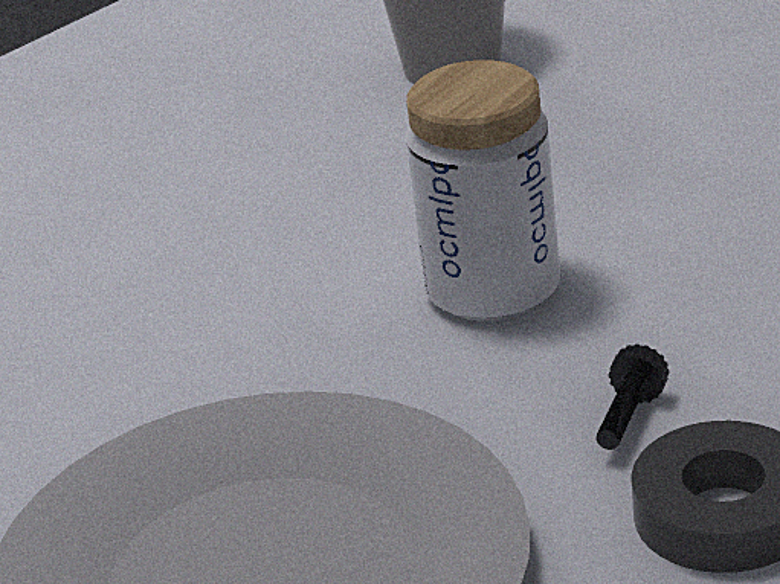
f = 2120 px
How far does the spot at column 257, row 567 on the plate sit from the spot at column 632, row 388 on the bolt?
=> roughly 17.4 centimeters
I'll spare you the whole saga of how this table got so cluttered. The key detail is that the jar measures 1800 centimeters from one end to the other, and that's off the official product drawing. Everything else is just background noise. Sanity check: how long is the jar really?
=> About 11.5 centimeters, going by the photo. Is 1800 centimeters a typo?
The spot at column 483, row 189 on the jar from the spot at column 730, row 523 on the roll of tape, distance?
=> roughly 20 centimeters
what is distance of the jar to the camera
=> roughly 91.2 centimeters
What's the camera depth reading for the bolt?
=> roughly 87.7 centimeters
